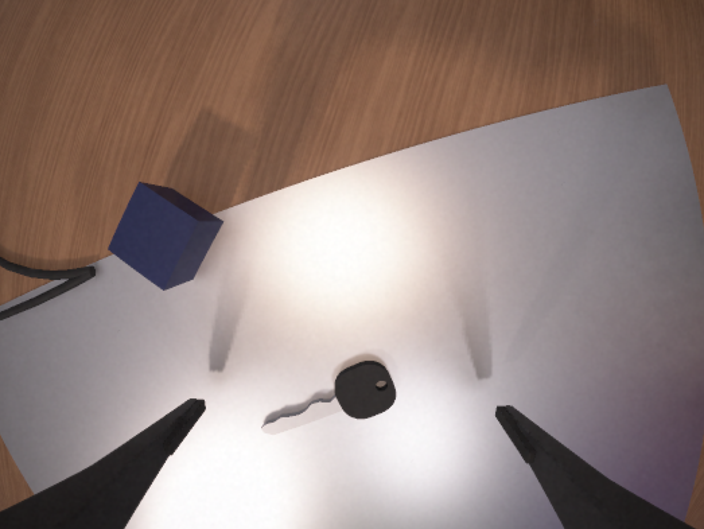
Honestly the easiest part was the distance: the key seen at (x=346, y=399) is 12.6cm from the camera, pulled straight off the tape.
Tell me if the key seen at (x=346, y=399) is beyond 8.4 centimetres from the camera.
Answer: Yes
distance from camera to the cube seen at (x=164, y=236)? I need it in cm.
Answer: 9.9 centimetres
